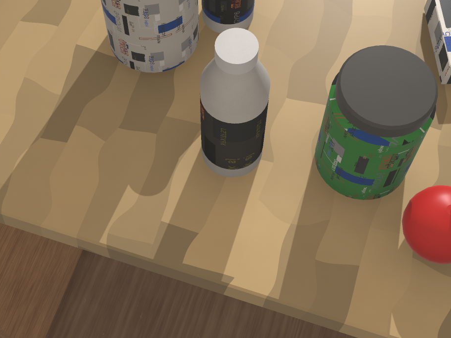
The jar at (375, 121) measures 0.075m across.
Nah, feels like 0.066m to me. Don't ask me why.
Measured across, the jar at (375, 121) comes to 0.075m.
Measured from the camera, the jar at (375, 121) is 0.539m away.
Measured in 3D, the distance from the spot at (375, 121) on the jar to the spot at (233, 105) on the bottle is 0.099m.
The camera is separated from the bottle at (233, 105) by 0.554m.
